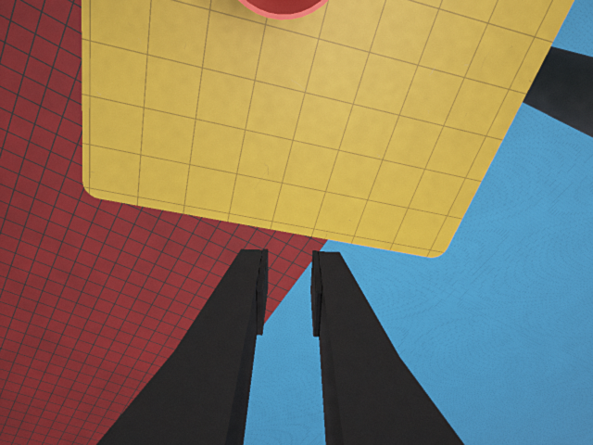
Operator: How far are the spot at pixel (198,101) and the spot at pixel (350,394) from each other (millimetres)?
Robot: 358
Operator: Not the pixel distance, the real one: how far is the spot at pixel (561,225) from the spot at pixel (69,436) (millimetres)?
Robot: 1429
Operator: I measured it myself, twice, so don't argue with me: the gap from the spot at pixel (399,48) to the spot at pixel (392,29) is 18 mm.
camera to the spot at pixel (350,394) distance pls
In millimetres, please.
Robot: 74
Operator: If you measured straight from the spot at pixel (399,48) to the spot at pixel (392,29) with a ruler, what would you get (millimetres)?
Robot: 18
